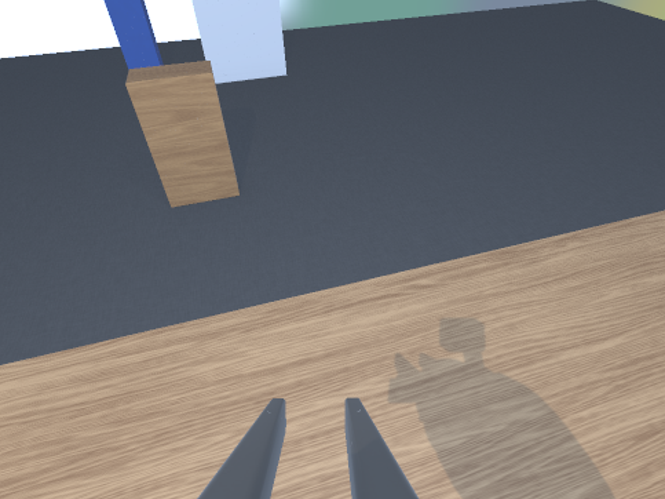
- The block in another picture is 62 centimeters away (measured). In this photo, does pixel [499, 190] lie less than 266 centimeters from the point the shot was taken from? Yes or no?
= Yes
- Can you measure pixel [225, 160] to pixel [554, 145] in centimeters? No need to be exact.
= 178
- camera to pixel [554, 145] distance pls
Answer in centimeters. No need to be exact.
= 224
